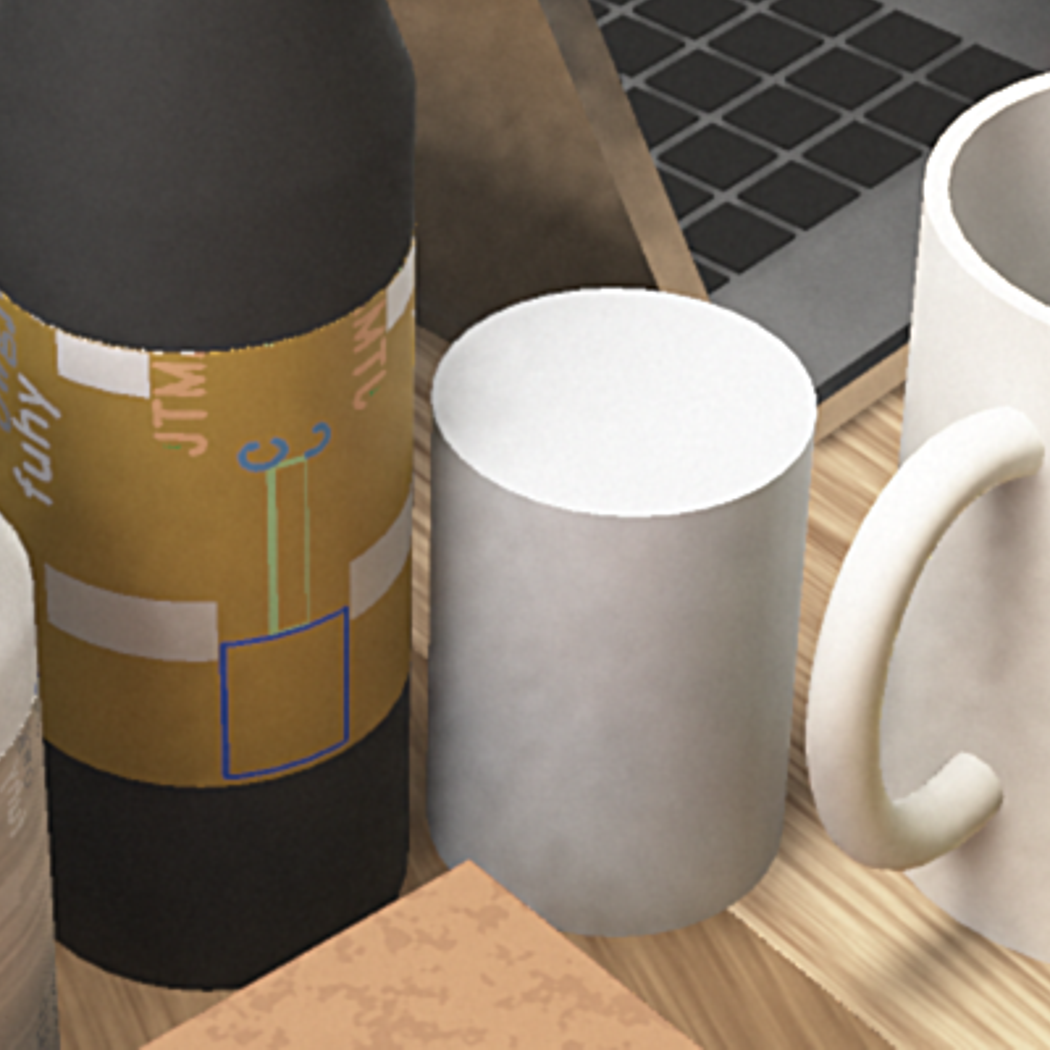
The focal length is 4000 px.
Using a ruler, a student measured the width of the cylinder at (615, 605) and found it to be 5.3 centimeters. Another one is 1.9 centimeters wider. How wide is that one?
7.2 centimeters
